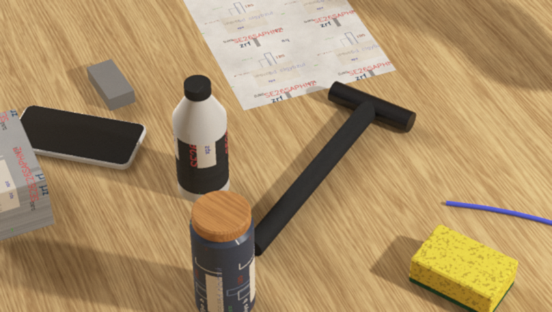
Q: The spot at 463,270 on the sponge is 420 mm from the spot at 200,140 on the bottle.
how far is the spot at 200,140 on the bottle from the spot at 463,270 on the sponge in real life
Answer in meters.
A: 0.42 m
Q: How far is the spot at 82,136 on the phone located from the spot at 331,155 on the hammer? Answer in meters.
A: Approximately 0.4 m
